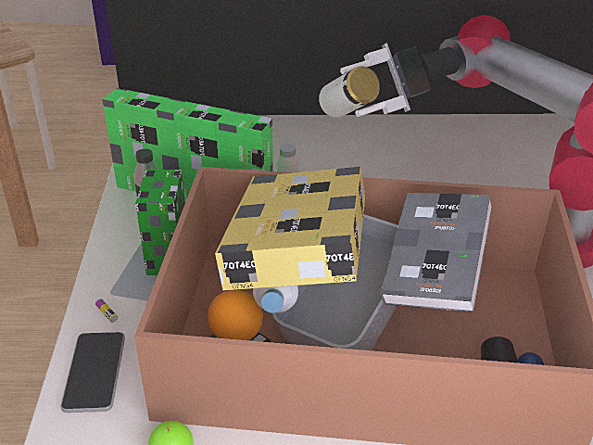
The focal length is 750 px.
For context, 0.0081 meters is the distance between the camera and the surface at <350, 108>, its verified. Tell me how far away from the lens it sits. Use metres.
0.0081 meters can't be right. It looks like about 1.355 meters.
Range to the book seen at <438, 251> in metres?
1.094 meters
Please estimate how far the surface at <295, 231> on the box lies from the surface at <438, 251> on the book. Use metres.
0.223 meters
